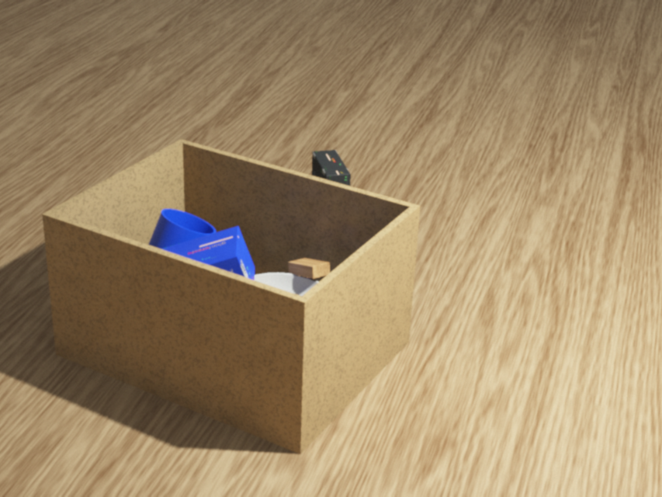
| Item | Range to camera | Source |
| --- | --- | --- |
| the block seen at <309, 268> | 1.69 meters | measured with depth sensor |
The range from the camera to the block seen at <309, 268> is 1.69 meters.
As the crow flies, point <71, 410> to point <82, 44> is 1.64 meters.
